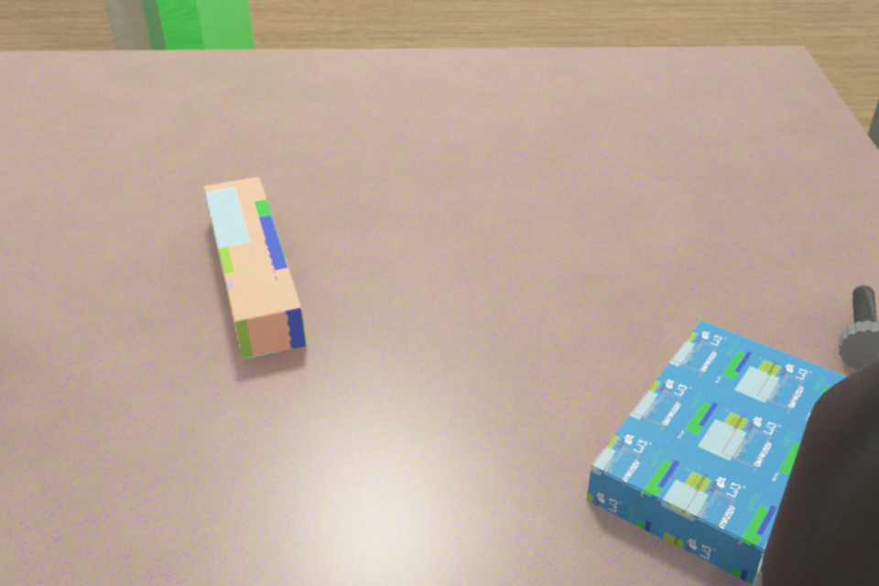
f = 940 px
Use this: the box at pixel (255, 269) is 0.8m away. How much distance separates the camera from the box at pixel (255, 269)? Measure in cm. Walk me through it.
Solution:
Depth = 80.0 cm (given)
There's nothing to calculate: the depth is 80.0 cm.
